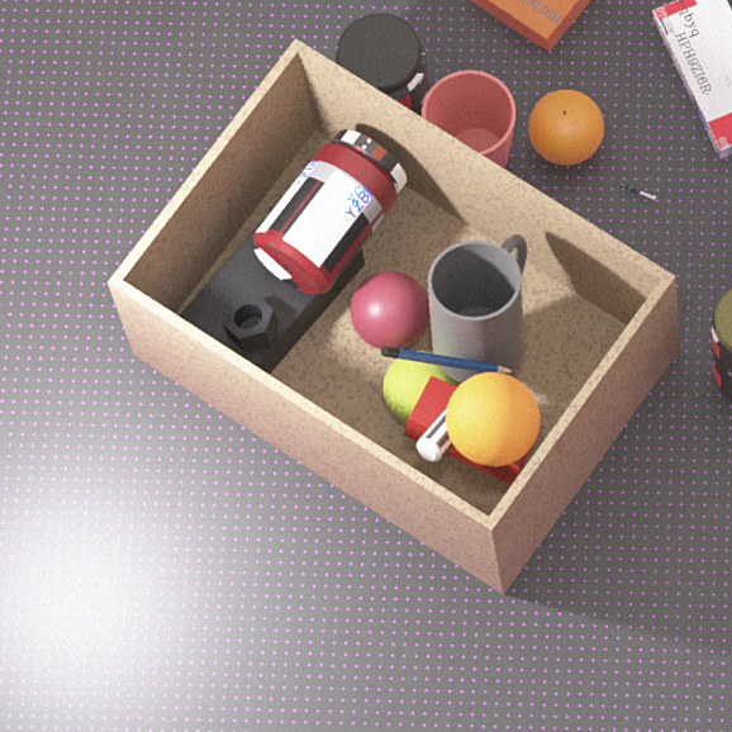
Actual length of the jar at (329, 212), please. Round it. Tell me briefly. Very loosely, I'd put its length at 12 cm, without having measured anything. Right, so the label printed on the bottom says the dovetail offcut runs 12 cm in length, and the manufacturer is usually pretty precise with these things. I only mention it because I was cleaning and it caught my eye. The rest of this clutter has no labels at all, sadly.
Along its longest axis, the jar at (329, 212) measures 14 cm.
